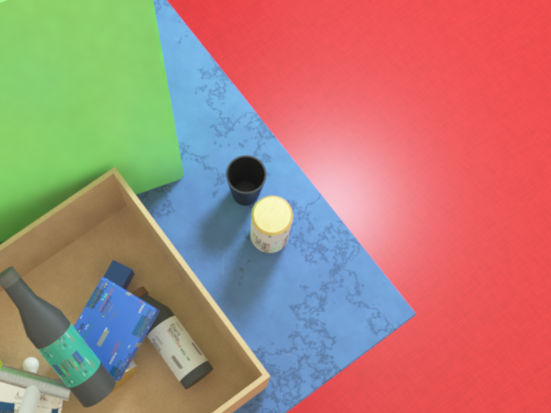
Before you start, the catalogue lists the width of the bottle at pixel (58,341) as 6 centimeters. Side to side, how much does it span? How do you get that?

True size = 6.0 cm (as stated)
Answer: 6.0 cm
